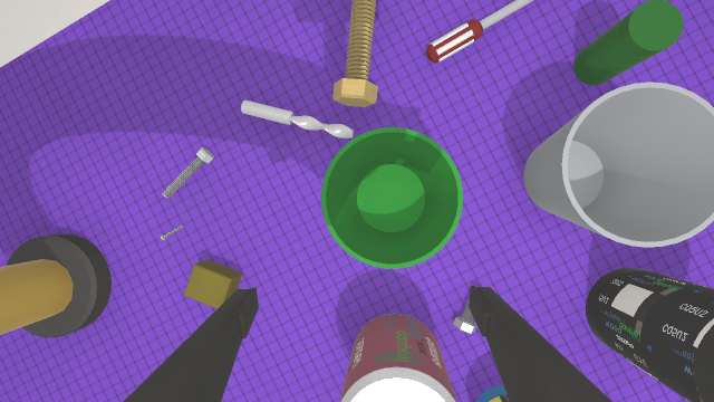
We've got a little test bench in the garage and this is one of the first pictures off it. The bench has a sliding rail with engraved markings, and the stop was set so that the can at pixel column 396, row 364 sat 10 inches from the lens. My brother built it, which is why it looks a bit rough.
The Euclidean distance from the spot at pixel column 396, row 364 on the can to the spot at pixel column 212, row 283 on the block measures 7.8 inches.
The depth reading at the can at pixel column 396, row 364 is 10 inches.
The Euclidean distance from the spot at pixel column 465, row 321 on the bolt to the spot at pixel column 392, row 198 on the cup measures 5.3 inches.
